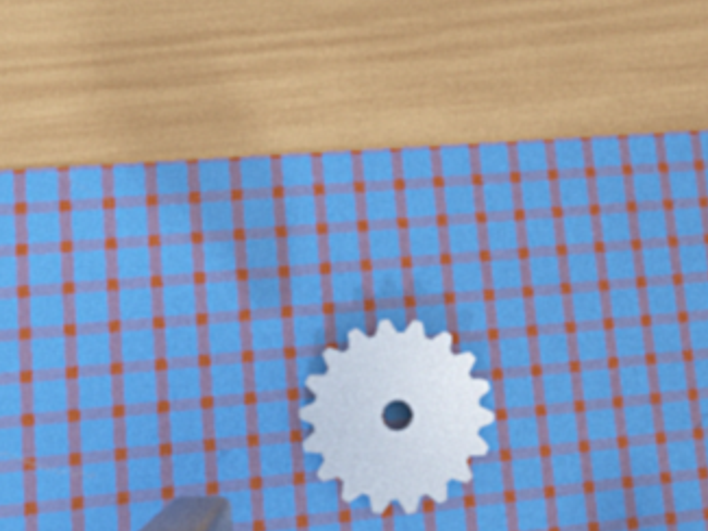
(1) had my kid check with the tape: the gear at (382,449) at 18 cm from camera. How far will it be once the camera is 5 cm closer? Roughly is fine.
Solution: 13 cm
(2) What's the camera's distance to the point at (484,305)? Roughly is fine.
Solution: 20 cm
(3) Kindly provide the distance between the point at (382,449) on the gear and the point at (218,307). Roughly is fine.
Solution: 5 cm
